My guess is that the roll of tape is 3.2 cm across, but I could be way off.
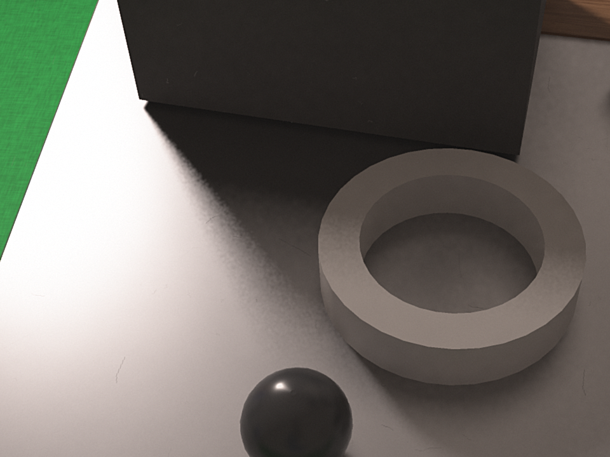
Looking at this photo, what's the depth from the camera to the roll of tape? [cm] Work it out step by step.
Physical size ~ 10.6 cm
Opposite edges: (319, 266), (584, 266)
Size in pixels = 584 - 319 = 265 px
Focal length ~ 1020 px
Distance from the camera = focal length * physical size / size in pixels = 1020 * 10.6 / 265 = 40.8 cm
